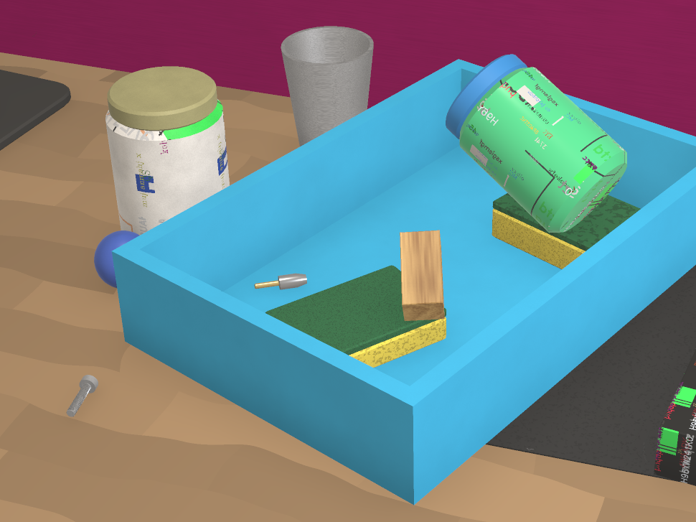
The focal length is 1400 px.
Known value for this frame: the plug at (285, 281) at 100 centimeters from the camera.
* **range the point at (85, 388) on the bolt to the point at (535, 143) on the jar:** 34.3 centimeters
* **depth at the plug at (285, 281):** 100 centimeters
